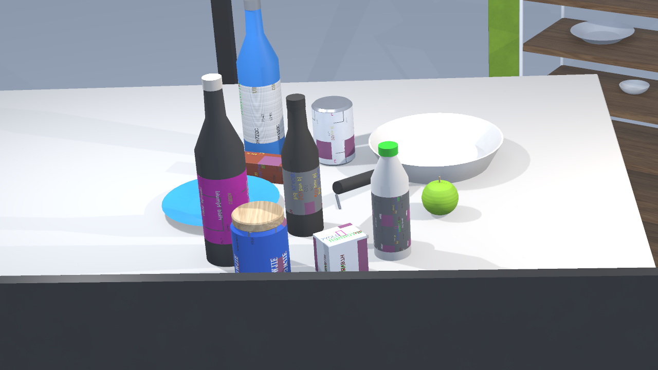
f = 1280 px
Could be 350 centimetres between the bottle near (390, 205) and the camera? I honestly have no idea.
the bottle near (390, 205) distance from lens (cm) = 194
